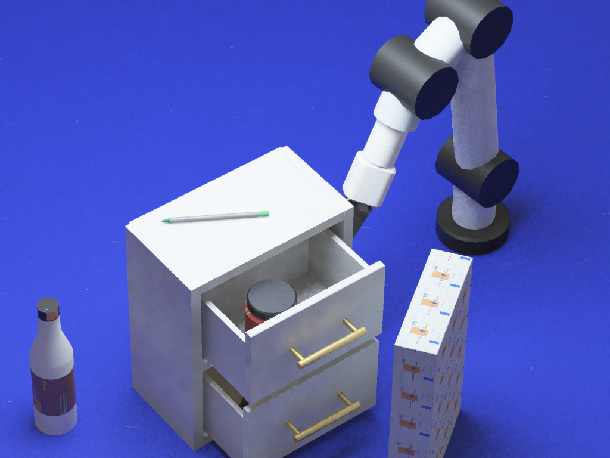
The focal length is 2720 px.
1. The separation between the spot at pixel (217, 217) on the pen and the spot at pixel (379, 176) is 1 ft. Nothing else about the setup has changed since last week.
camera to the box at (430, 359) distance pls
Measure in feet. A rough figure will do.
That's 13 ft.
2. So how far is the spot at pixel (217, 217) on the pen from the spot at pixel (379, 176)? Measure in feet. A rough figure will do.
The answer is 1 ft.
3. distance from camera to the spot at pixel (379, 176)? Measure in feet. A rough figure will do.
It's 14 ft away.
